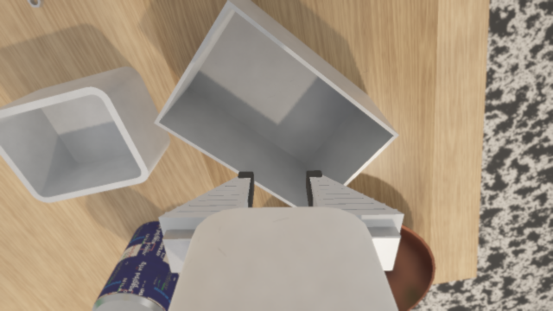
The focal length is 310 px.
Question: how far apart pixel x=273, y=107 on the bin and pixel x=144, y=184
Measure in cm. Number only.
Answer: 17.7

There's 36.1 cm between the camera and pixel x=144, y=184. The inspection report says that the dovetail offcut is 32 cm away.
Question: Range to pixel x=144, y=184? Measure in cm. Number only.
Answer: 36.1

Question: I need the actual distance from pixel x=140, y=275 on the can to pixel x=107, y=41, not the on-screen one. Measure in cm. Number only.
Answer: 22.5

